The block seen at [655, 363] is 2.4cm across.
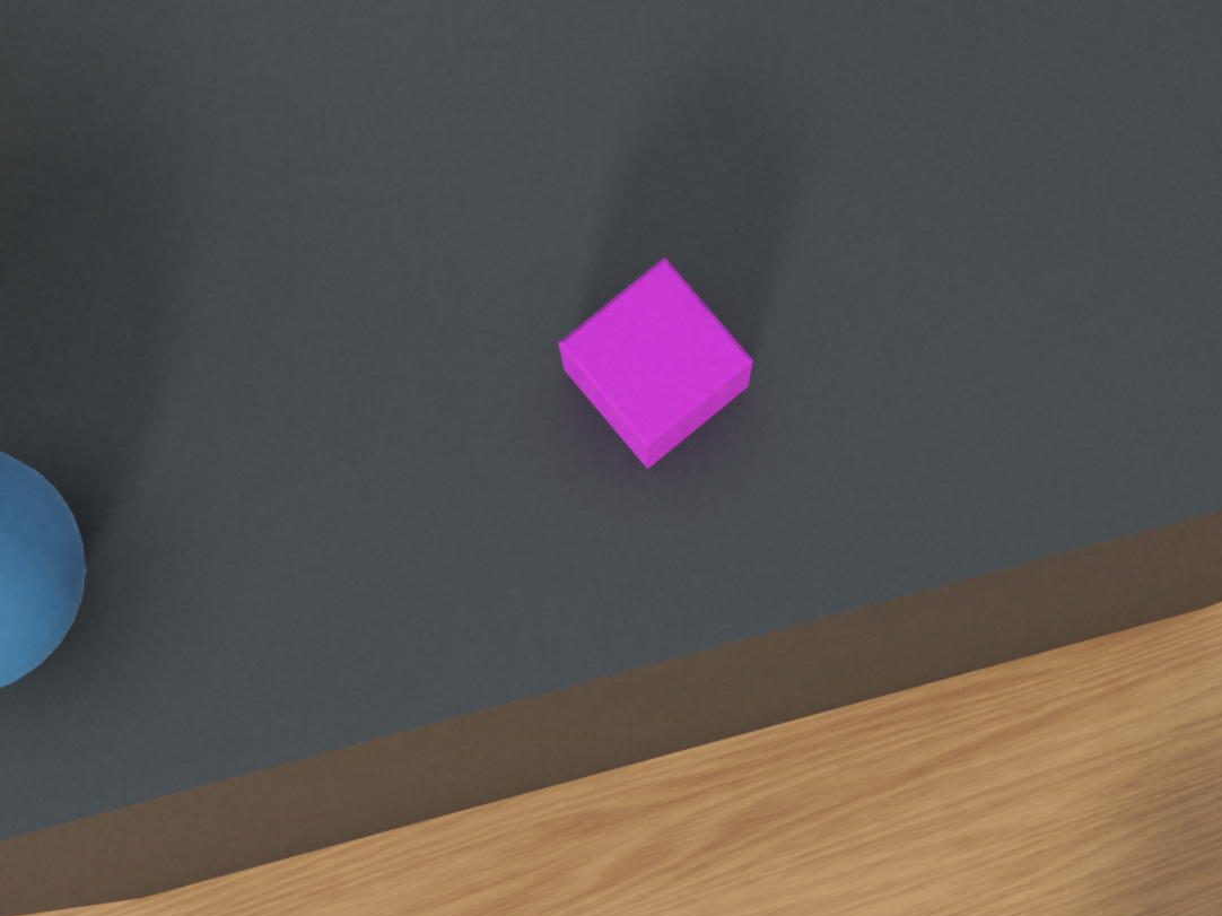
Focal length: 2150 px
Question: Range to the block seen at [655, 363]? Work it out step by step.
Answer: True span: about 2.4 cm (as stated)
Edge pixels: (599, 409), (713, 314)
Span in pixels = sqrt((713 - 599)^2 + (409 - 314)^2) = 148 px
Distance from the camera = focal length * true span / span in pixels = 2150 * 2.4 / 148 = 34.9 cm
